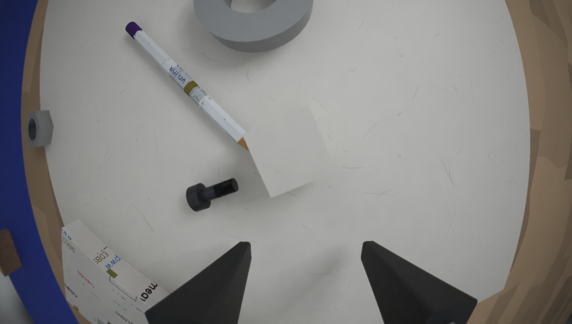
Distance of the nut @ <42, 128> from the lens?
120 millimetres
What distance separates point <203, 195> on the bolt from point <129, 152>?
66 millimetres
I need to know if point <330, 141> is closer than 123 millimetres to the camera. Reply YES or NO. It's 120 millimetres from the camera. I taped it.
YES
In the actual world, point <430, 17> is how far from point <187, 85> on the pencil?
147 millimetres
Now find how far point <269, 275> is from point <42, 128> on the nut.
216 millimetres
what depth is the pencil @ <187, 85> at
111 millimetres
